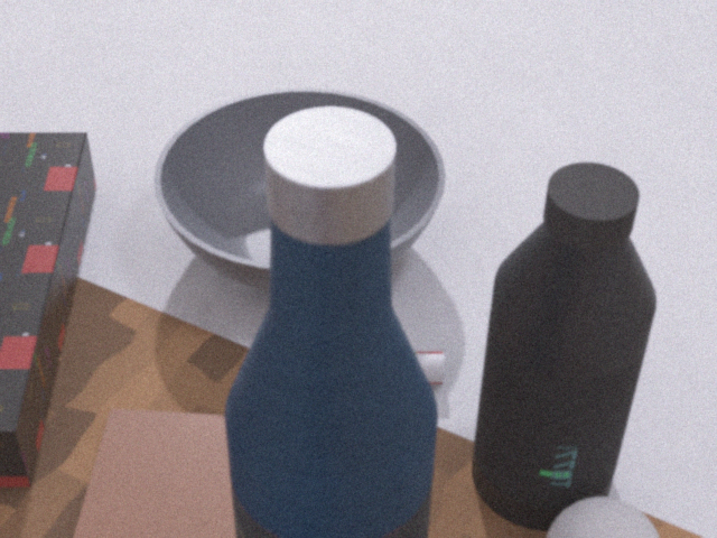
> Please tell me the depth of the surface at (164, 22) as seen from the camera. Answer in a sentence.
The camera is 746mm from the surface at (164, 22).
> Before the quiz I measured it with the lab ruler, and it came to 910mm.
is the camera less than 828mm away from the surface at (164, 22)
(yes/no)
no
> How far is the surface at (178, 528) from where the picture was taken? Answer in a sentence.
It's 570mm away.
